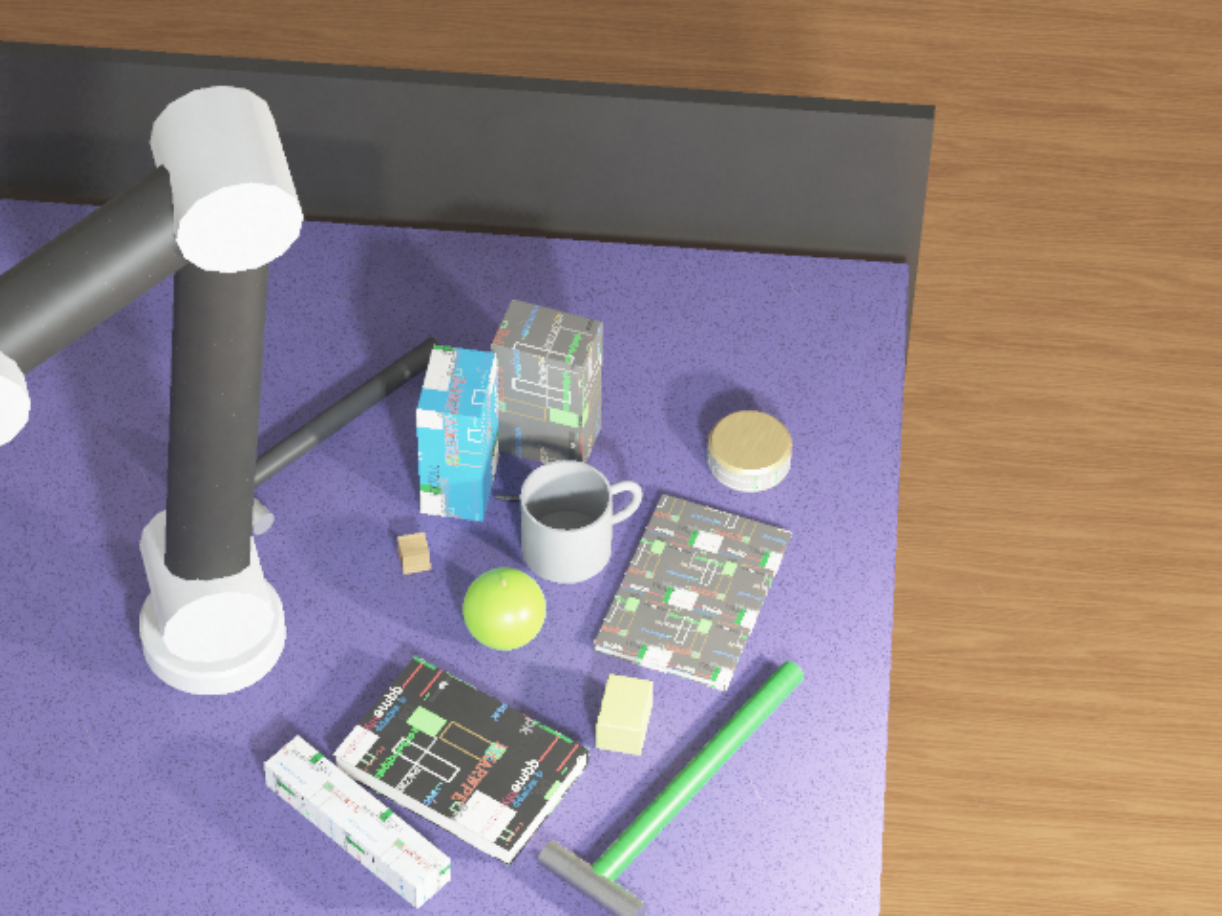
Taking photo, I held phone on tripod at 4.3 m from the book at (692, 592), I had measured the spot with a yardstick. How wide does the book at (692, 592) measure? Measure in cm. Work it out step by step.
Depth ~ 430.0 cm, as given
Opposite edges: (631, 565), (754, 617)
Size in the image = sqrt((754 - 631)**2 + (617 - 565)**2) = 134 px
Focal length ~ 3620 px
Actual size = depth * size in the image / focal length = 430.0 * 134 / 3620 = 15.9 cm
